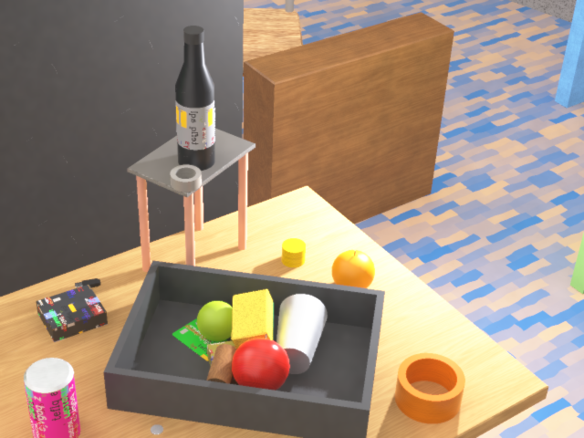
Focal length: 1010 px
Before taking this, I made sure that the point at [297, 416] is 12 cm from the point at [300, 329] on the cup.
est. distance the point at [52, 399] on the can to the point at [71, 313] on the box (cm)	21
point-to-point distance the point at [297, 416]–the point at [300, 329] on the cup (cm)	12
